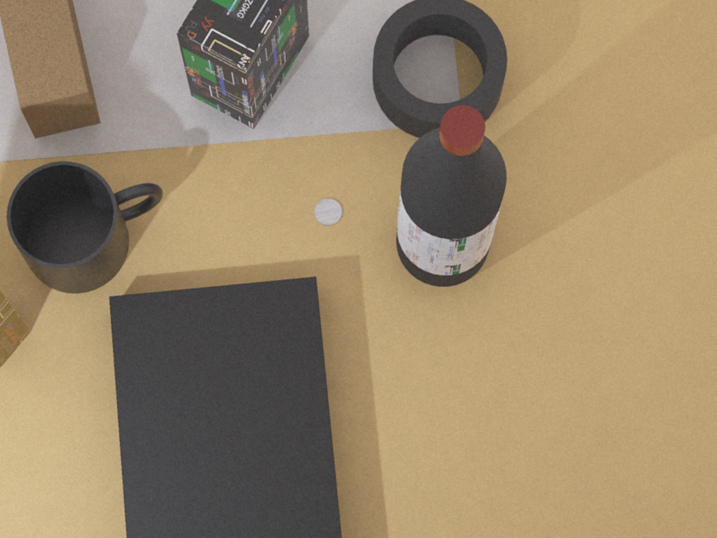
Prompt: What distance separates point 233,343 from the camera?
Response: The camera is 1.59 meters from point 233,343.

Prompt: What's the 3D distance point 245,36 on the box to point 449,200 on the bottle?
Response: About 0.22 meters apart.

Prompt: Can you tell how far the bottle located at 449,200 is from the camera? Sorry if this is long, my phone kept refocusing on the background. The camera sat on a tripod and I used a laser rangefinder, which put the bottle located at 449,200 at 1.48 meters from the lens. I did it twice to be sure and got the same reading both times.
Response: 1.48 meters, going by the figure you gave.

